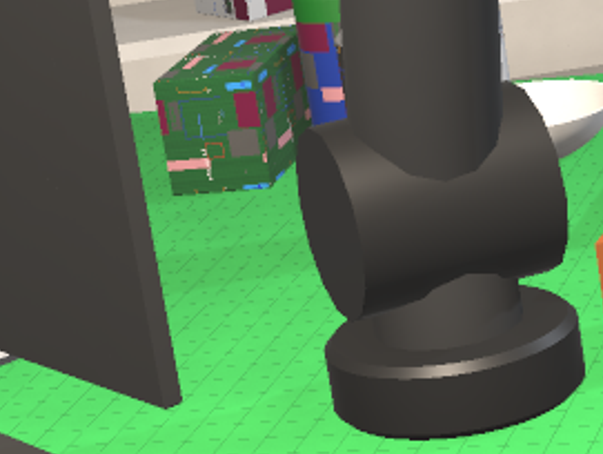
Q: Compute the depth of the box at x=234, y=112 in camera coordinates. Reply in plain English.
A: Looks like 1624 mm.
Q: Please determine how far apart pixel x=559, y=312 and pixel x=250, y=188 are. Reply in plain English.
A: Estimated: 458 mm.
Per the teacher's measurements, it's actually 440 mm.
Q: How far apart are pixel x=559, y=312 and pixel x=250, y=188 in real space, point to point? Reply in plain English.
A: I get 440 mm.
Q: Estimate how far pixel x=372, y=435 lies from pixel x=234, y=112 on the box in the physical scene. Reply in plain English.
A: Straight line: 446 mm.
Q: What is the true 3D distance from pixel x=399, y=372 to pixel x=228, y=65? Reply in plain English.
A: 488 mm
